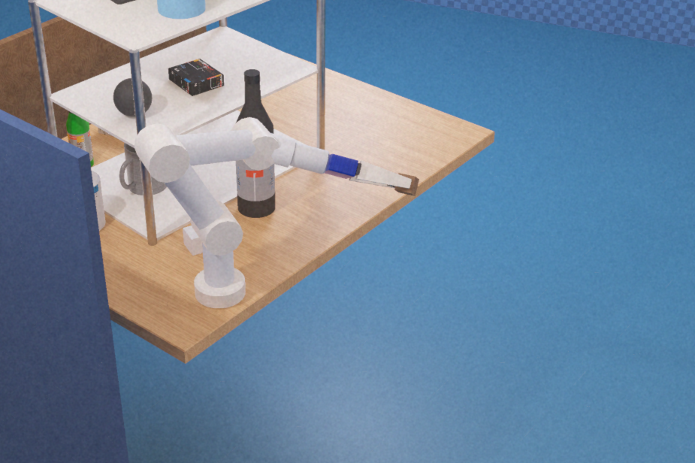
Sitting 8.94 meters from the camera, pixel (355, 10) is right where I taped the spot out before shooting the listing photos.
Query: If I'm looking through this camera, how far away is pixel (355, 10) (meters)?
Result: 8.94
